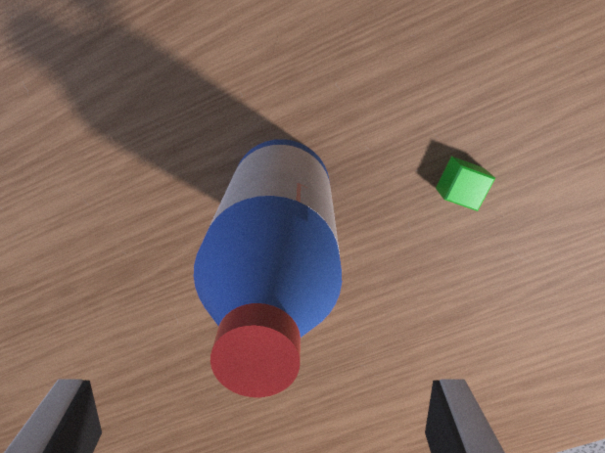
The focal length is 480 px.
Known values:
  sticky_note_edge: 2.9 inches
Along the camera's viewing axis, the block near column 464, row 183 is 12 inches out.
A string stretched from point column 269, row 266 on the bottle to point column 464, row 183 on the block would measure 7 inches.
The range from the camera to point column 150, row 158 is 13 inches.
